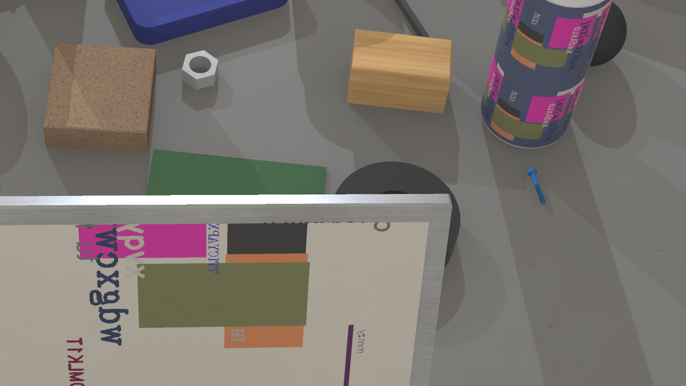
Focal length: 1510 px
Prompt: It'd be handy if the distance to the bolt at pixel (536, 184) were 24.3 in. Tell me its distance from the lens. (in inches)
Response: ~34 in

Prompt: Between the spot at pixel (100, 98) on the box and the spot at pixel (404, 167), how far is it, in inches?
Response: ~6.9 in

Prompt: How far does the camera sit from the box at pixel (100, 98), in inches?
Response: ~33.5 in

